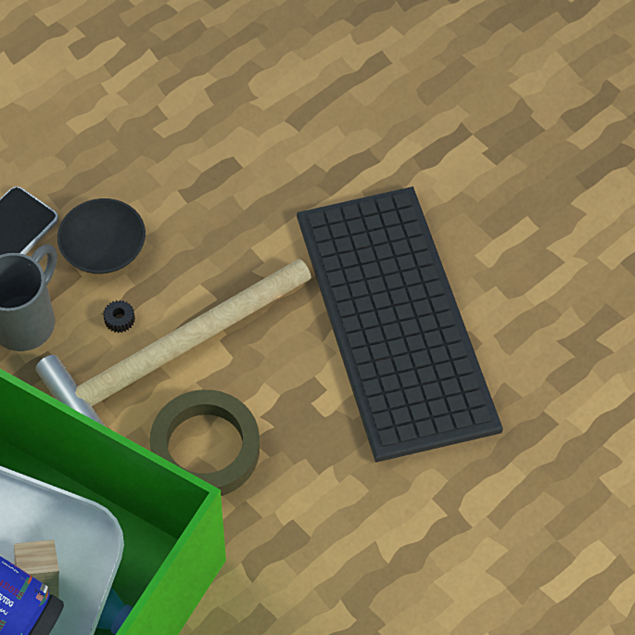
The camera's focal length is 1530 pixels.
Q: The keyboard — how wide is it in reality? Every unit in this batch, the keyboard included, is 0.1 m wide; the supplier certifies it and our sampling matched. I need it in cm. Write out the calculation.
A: True span ≈ 10.0 cm (given)
There's nothing to calculate: the width is 10.0 cm.
